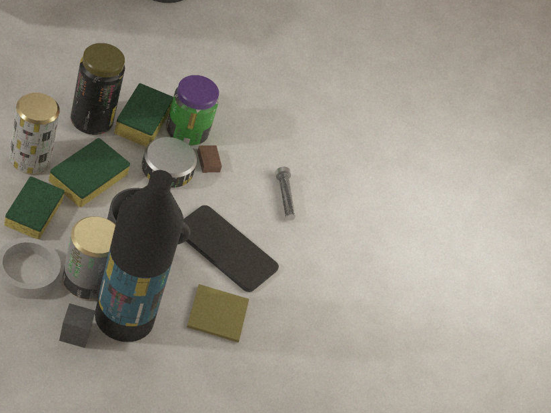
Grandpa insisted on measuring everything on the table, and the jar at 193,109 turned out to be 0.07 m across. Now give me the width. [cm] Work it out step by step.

Real size ≈ 7.0 cm (from the question)
So the width is 7.0 cm.
